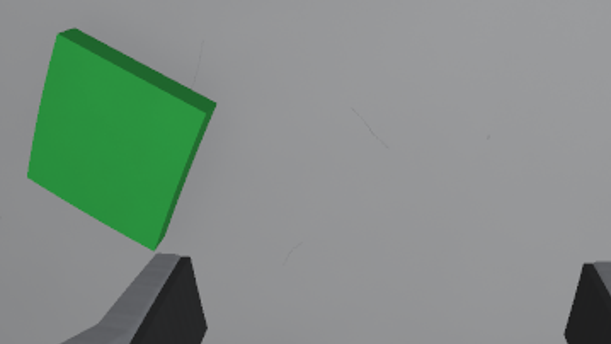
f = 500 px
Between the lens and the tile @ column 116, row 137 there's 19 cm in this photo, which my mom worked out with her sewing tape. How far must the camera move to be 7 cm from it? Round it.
12 cm
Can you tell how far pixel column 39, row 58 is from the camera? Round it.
20 cm
